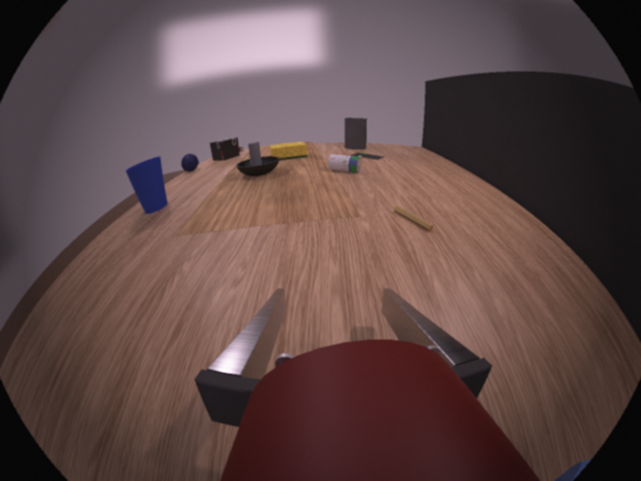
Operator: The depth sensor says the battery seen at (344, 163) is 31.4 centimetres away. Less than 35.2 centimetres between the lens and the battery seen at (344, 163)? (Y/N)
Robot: Y
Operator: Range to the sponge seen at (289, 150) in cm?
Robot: Along the camera's viewing axis, the sponge seen at (289, 150) is 41.3 centimetres out.
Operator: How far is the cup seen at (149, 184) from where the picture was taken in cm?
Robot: The cup seen at (149, 184) is at a depth of 22.3 centimetres.
